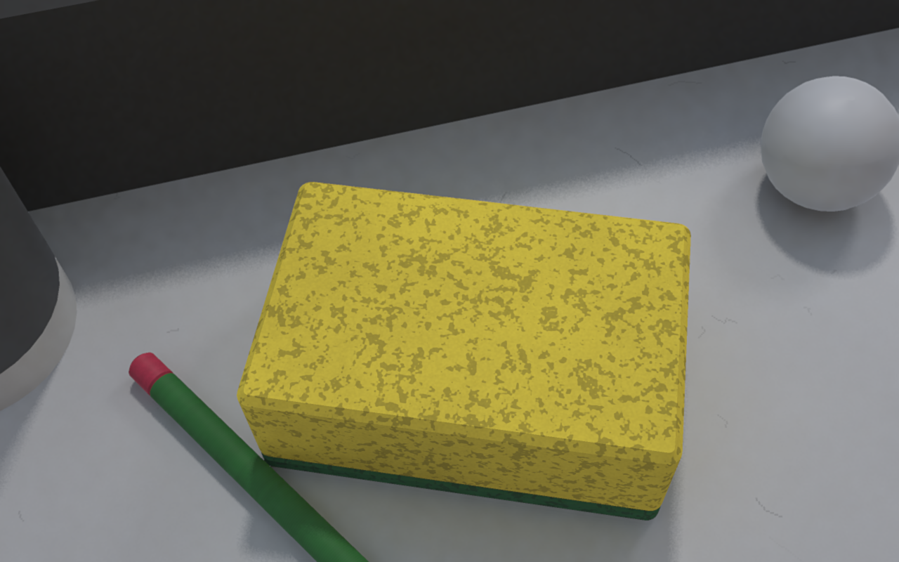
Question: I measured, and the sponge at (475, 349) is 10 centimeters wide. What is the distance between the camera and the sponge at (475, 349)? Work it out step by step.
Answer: Real size ≈ 10.0 cm, as given
Opposite edges: (261, 314), (685, 375)
Apparent size = √((685 - 261)² + (375 - 314)²) = 428 px
Focal length ≈ 1020 px
Distance = focal length · real size / apparent size = 1020 · 10.0 / 428 = 23.8 cm
